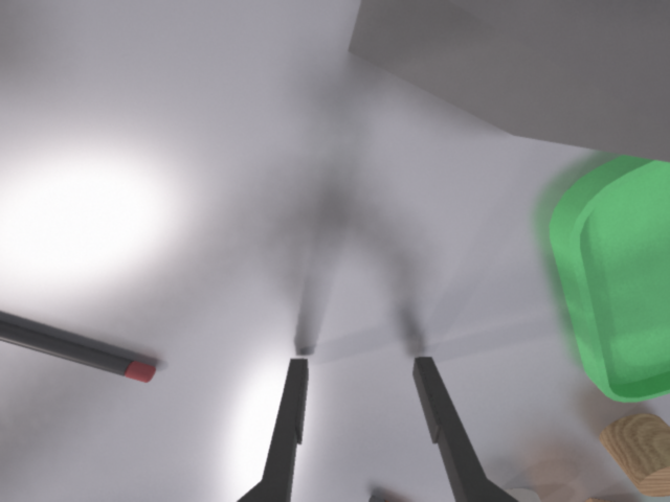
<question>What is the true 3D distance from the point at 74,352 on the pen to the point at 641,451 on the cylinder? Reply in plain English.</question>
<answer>The point at 74,352 on the pen and the point at 641,451 on the cylinder are 28 cm apart.</answer>
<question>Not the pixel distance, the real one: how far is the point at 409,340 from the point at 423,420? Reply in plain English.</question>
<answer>Between the point at 409,340 and the point at 423,420, the distance is 6 cm.</answer>
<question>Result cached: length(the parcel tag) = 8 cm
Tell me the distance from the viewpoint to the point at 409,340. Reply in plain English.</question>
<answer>The point at 409,340 is at a depth of 13 cm.</answer>
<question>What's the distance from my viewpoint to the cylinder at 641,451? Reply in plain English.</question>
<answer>The cylinder at 641,451 has a depth from the camera of 14 cm.</answer>
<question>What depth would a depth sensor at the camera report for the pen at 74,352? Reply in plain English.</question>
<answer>The distance between the lens and the pen at 74,352 is 12 cm.</answer>
